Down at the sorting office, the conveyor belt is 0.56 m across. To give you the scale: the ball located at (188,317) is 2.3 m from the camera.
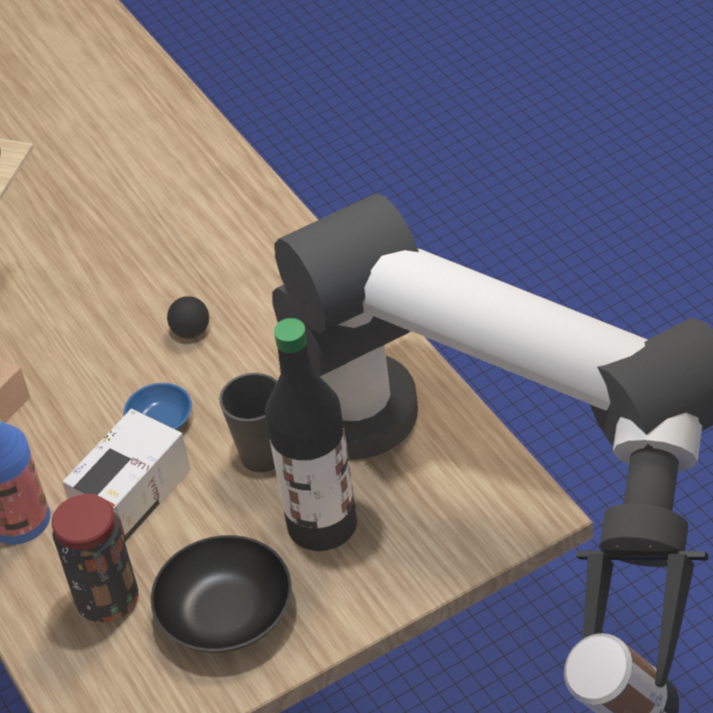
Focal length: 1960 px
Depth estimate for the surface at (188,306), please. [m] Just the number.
2.3

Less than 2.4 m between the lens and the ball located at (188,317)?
Yes

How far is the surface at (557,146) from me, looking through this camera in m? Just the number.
3.6

